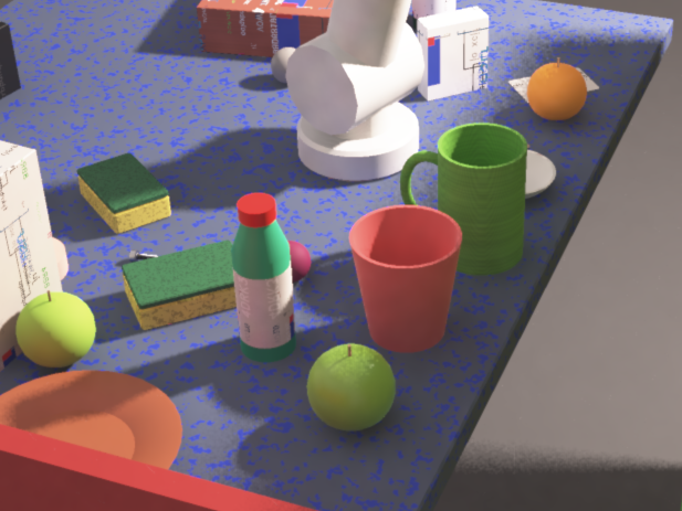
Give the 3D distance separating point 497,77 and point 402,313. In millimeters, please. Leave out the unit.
504
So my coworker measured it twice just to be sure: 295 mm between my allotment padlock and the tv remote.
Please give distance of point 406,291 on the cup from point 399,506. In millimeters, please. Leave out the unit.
183
